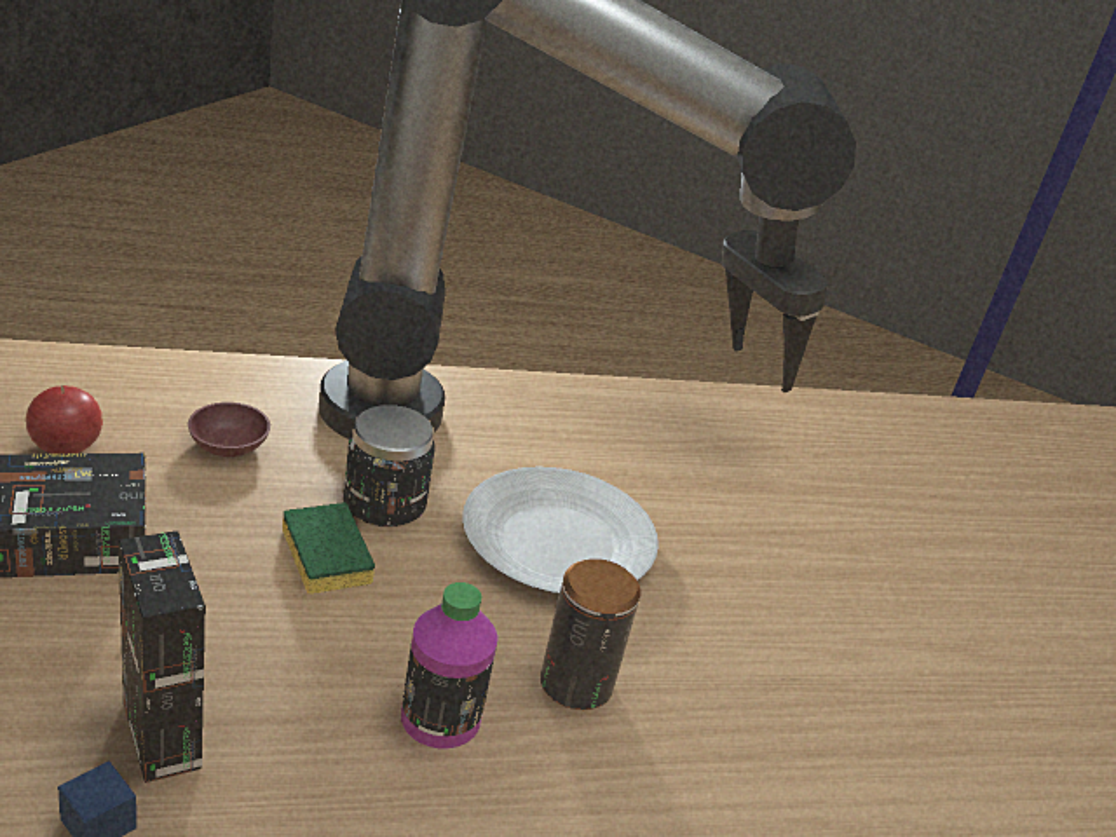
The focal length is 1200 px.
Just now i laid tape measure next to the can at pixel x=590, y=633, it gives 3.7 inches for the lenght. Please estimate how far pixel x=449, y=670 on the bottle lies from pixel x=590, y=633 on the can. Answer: 3.6 inches
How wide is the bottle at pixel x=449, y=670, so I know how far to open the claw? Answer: 1.9 inches
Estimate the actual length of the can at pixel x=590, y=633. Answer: 3.7 inches
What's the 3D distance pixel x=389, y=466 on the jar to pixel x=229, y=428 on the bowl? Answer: 6.5 inches
